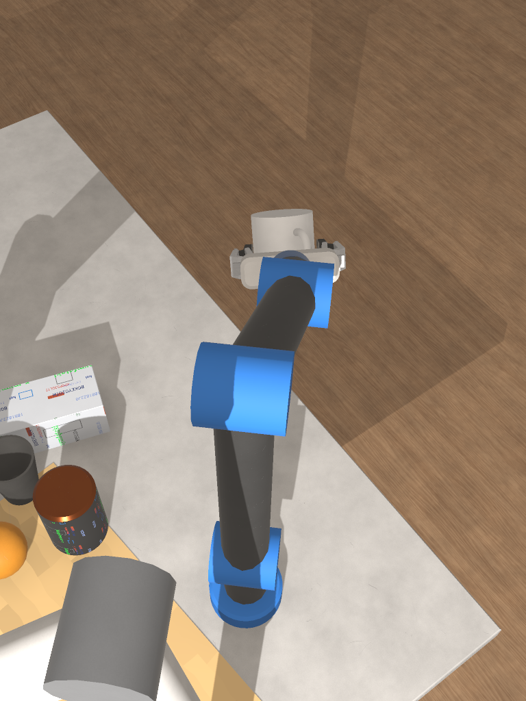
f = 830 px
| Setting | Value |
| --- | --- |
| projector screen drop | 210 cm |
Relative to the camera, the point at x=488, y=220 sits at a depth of 240.7 cm.
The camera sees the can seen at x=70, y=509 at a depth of 96 cm.
